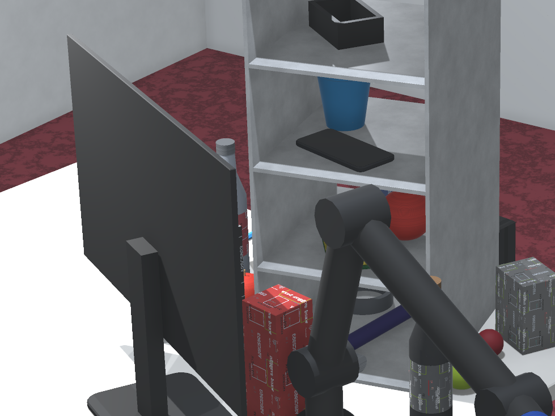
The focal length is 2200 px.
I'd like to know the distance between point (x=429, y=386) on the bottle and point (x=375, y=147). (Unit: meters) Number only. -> 0.37
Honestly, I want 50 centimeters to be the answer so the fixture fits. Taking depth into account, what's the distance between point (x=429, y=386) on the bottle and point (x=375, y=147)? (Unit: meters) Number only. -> 0.37
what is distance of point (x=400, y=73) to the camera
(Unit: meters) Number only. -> 3.03
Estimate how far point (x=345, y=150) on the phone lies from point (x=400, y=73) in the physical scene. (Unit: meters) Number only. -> 0.19
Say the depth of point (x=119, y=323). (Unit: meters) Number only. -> 3.43
